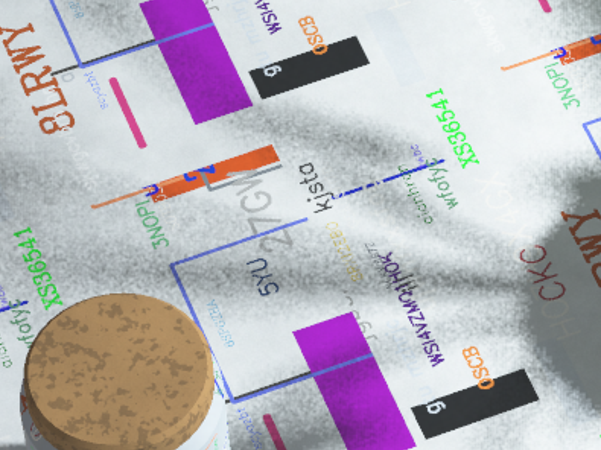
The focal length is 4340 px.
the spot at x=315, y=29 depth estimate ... 1.93 metres
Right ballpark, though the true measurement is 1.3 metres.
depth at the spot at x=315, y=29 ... 1.3 metres
